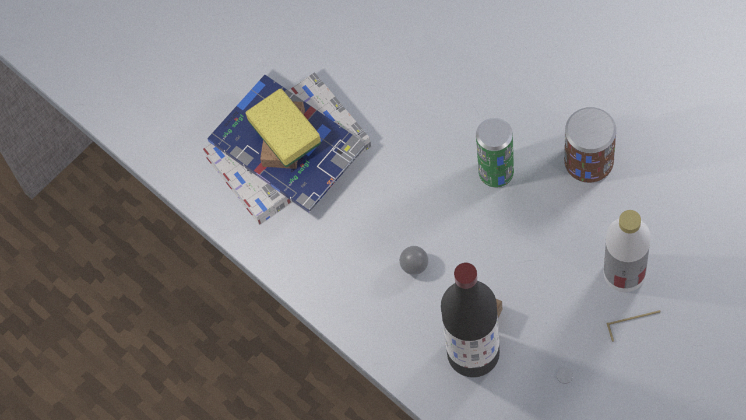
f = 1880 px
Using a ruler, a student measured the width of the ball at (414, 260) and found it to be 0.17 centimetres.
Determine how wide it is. I think there's been a mix-up: it looks like 4 centimetres, not 0.17 centimetres.
